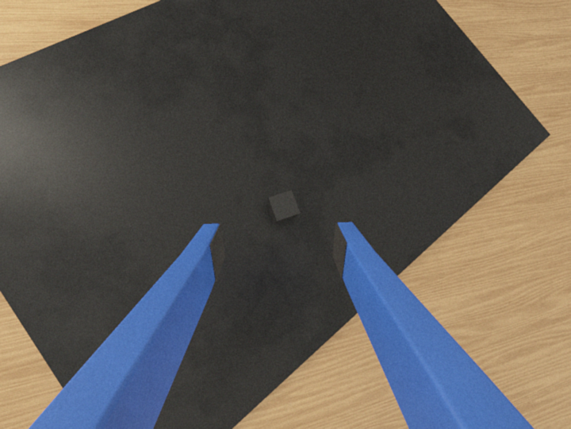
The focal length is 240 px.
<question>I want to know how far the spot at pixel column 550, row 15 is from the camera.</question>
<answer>32.4 cm.</answer>
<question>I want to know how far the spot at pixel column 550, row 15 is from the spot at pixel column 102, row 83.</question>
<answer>55.8 cm.</answer>
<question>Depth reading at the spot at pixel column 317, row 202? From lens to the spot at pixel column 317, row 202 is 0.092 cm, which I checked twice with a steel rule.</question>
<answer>I think there's been a mix-up: it looks like 22.5 cm, not 0.092 cm.</answer>
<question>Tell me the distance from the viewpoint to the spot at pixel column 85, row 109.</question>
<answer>20.9 cm.</answer>
